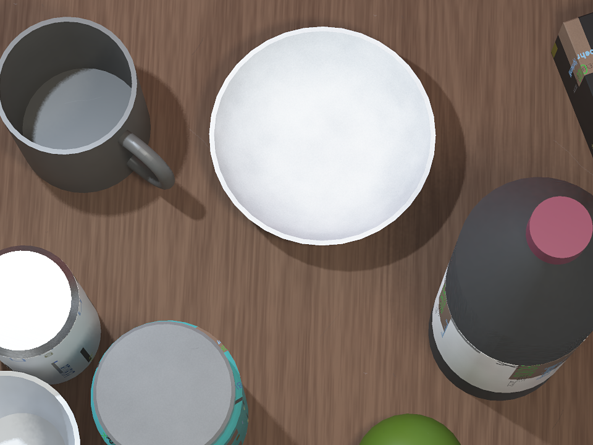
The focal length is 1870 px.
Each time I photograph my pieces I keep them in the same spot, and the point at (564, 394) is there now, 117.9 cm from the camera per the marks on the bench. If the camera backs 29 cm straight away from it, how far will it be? 146.9 cm
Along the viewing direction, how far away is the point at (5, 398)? 114.7 cm
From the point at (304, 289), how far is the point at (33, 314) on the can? 20 cm
